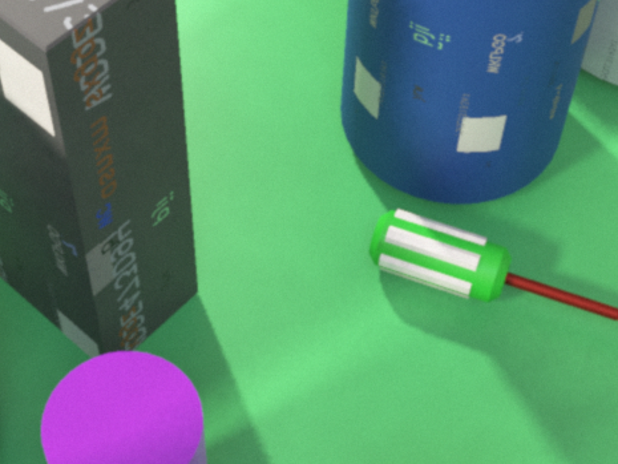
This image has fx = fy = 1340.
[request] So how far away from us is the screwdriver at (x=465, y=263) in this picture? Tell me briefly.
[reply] 45.5 cm.
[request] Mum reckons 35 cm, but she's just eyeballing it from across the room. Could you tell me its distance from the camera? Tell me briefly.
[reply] Looks like 45.5 cm.
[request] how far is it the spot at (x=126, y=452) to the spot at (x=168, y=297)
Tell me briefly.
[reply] Roughly 11.6 cm in a straight line.
